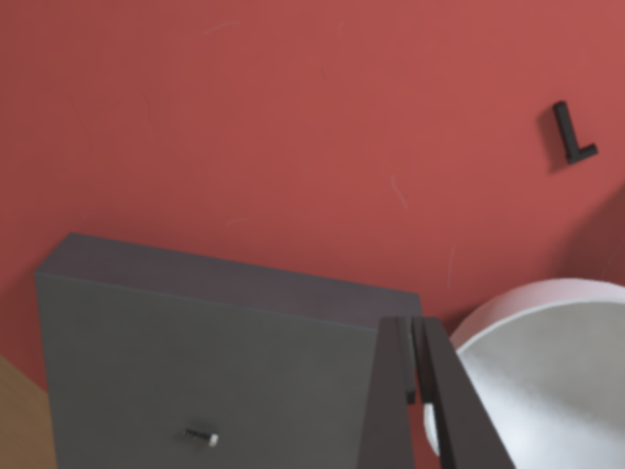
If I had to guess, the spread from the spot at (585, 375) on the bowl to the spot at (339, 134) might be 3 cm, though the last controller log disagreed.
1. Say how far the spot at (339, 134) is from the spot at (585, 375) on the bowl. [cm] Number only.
25.5
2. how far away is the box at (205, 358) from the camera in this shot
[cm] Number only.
33.5
